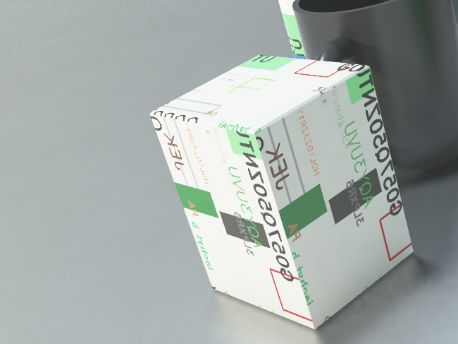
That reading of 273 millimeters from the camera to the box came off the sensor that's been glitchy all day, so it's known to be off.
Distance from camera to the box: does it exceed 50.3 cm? No.
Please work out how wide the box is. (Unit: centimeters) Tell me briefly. roughly 8.5 cm
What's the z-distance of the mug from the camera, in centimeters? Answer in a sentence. Its depth is about 40.5 cm.
